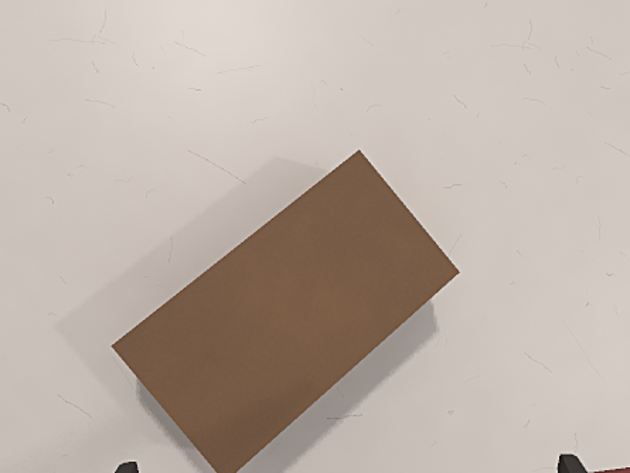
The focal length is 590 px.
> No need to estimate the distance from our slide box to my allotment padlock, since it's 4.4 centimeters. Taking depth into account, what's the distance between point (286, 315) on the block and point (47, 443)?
about 9.6 centimeters
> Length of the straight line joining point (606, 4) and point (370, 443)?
about 21.2 centimeters
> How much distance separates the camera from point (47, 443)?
about 20.7 centimeters
